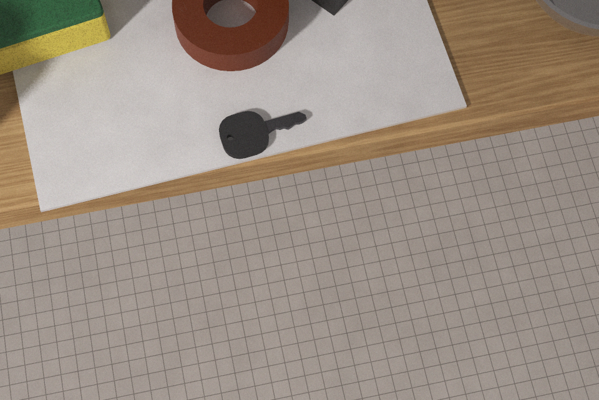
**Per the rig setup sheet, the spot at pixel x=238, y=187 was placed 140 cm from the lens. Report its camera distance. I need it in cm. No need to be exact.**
140 cm

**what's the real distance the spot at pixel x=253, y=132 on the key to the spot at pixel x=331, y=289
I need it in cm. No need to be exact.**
78 cm

